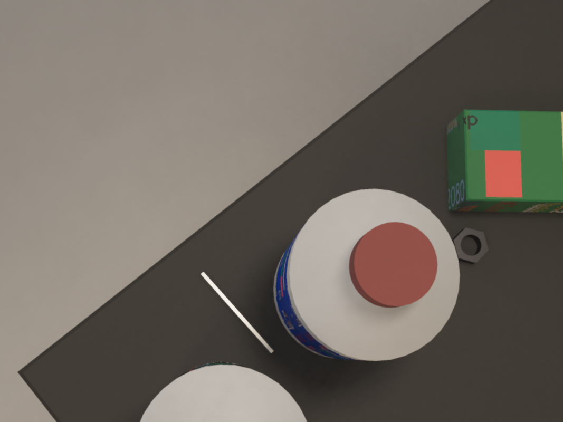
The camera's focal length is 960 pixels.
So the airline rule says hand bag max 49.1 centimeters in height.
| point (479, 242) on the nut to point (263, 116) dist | 95.7 centimeters |
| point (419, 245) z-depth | 34.2 centimeters |
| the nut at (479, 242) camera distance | 48.4 centimeters |
